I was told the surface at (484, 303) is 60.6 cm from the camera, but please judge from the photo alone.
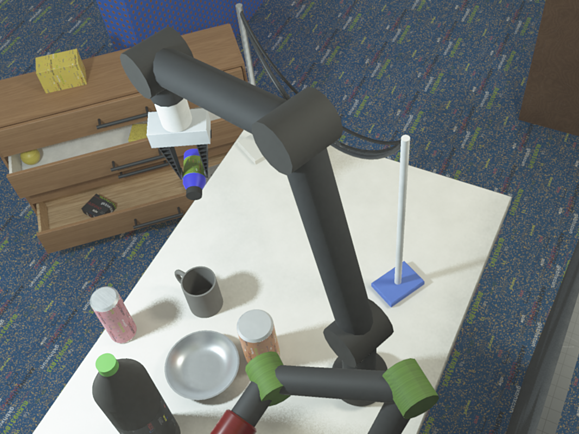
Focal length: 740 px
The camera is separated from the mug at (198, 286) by 147.4 cm.
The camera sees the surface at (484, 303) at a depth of 224.5 cm.
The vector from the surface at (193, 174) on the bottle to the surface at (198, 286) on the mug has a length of 23.8 cm.
